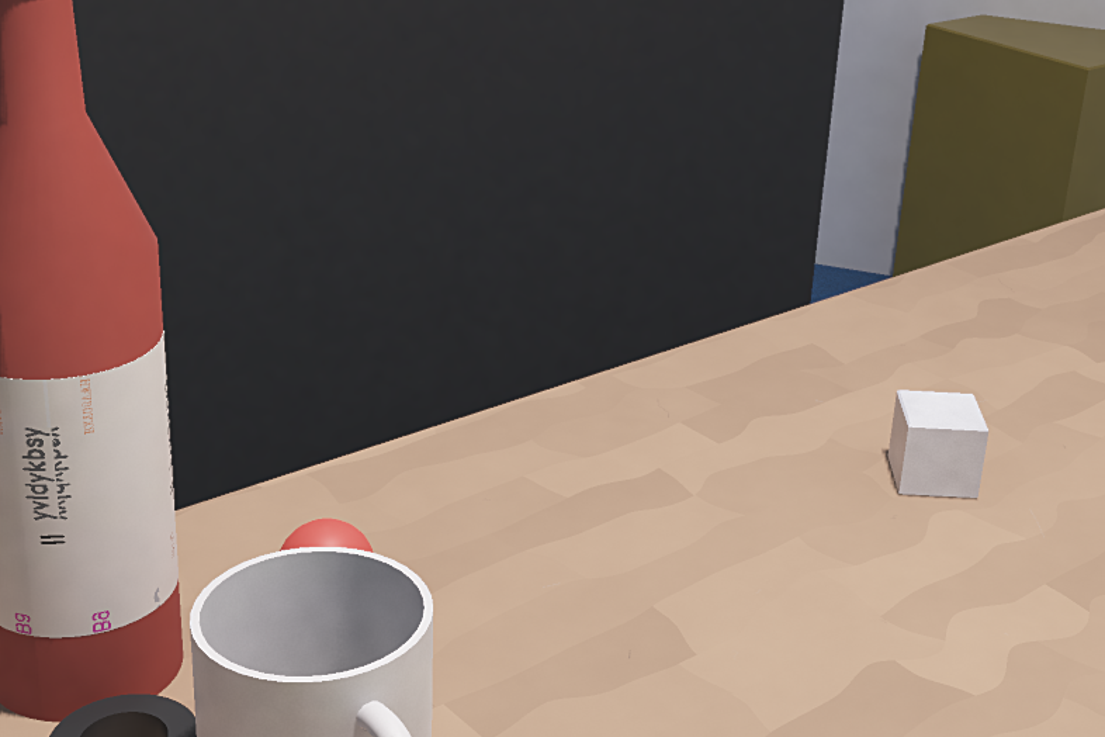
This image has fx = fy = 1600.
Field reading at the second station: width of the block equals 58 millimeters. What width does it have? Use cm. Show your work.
Real size = 5.8 cm (given)
So the width is 5.8 cm.
